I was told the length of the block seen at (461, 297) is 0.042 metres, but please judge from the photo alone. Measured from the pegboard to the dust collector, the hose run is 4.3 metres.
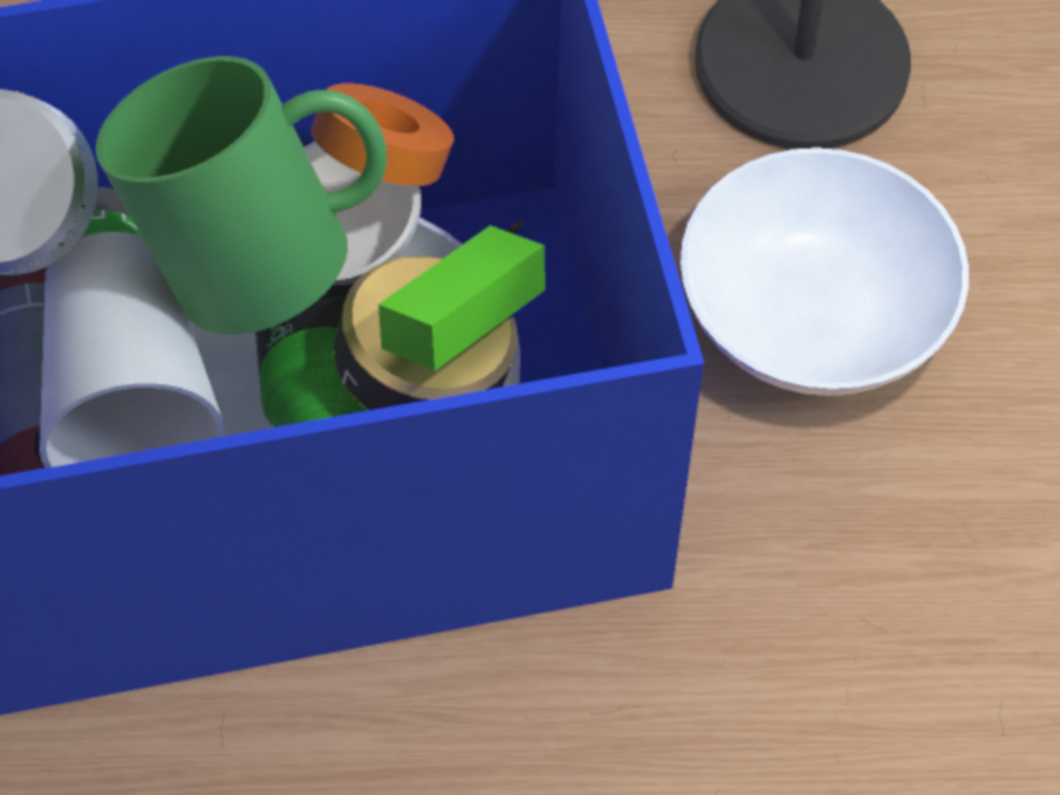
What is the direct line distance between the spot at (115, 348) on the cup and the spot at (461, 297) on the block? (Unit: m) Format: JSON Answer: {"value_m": 0.16}
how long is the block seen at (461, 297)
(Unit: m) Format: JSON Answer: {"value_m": 0.091}
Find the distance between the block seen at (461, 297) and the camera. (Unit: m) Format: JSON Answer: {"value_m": 1.218}
